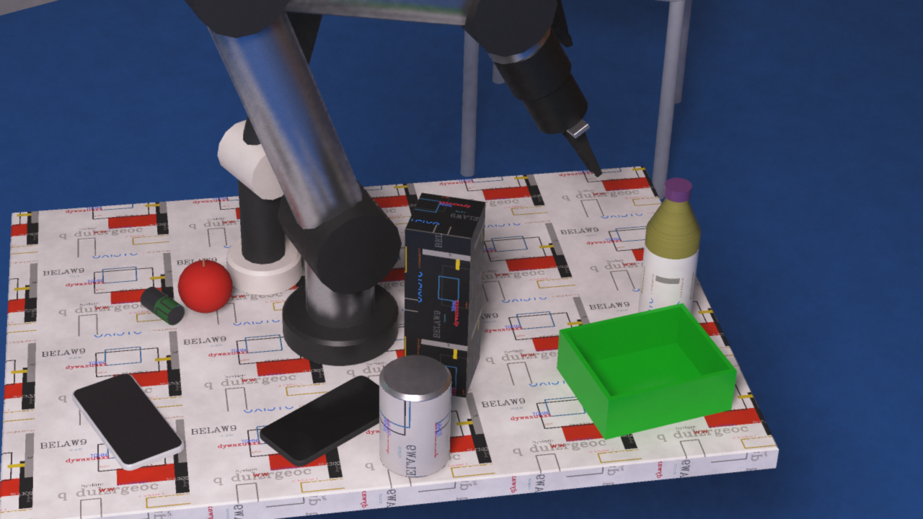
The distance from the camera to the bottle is 6.7 feet.
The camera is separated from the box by 6.4 feet.
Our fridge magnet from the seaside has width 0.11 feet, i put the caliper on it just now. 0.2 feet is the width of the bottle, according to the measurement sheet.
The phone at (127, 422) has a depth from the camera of 6.6 feet.
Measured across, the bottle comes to 0.2 feet.
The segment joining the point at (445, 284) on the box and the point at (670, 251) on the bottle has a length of 0.9 feet.
